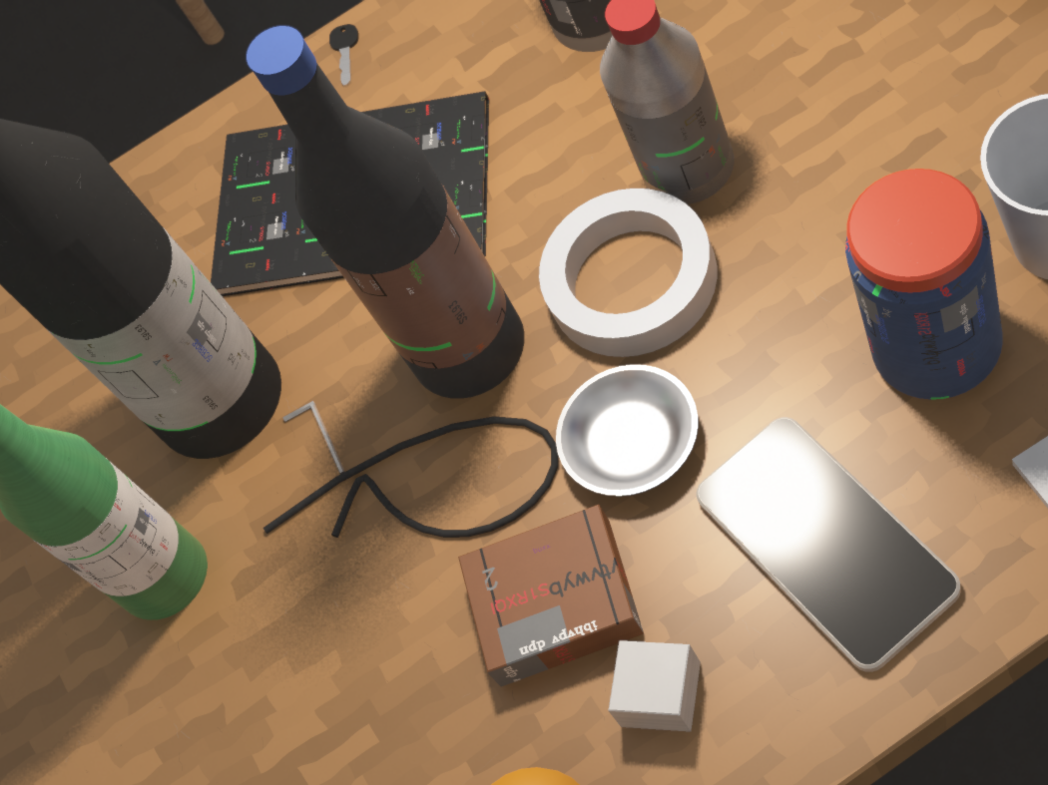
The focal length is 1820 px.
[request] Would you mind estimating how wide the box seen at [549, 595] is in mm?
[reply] 90 millimetres
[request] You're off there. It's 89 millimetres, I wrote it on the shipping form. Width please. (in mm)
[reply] 89 millimetres
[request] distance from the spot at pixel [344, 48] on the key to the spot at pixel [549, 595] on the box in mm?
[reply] 473 millimetres
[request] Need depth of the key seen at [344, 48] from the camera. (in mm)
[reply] 1284 millimetres
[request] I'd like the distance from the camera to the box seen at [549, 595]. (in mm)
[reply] 1023 millimetres
